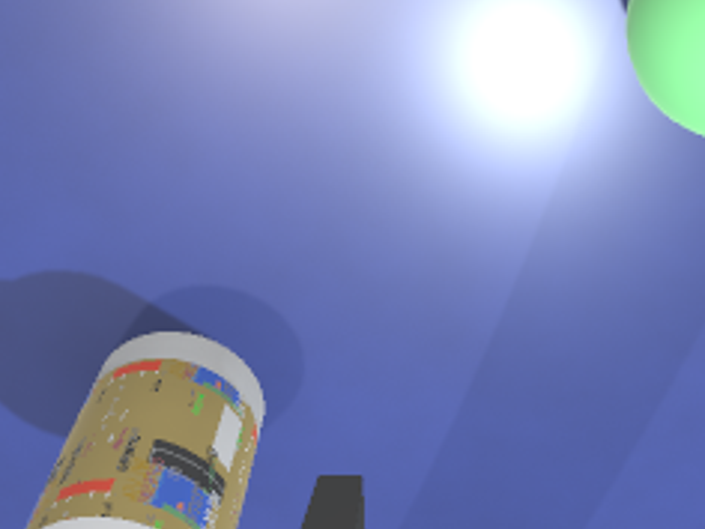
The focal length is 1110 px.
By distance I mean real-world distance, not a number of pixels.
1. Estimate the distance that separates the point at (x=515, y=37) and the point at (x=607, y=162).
1.8 inches.
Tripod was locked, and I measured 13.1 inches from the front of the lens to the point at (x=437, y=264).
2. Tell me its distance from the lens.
13.1 inches.
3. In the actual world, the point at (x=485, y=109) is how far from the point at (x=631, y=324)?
3.3 inches.
